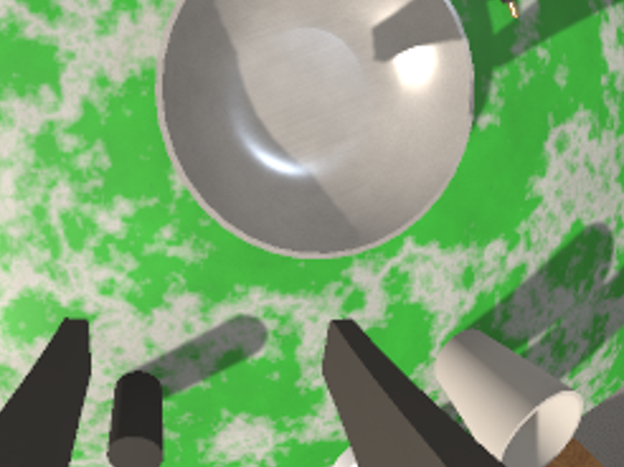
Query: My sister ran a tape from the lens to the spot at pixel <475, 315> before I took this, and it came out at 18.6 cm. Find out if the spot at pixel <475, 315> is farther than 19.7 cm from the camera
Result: No
